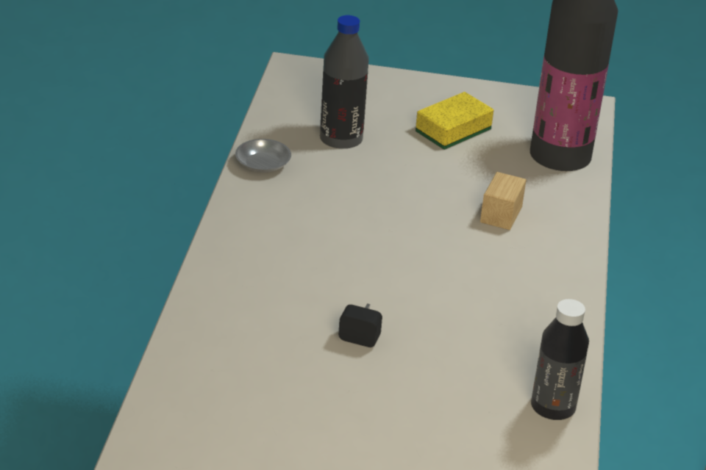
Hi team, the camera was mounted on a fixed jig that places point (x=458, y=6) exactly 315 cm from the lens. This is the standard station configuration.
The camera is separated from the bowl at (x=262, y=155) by 156 cm.
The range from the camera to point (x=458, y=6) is 315 cm.
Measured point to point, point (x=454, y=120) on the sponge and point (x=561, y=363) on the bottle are 43 cm apart.
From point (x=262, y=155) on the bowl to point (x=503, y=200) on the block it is 26 cm.
